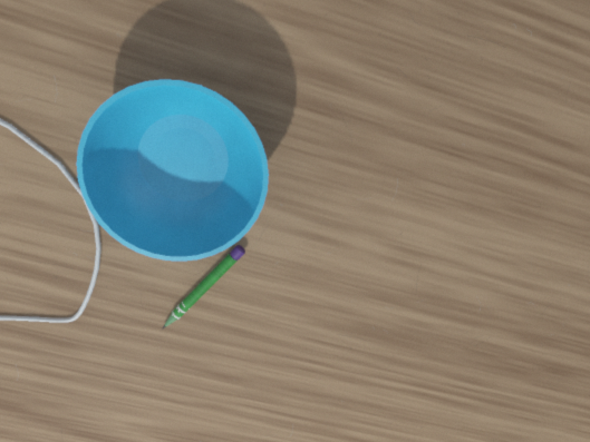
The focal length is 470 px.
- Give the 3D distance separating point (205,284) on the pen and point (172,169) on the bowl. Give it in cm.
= 8.5
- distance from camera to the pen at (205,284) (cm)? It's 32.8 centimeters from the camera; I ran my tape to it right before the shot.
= 32.8
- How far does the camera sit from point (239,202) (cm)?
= 29.4
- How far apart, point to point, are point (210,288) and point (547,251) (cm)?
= 24.3
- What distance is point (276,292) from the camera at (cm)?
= 34.3
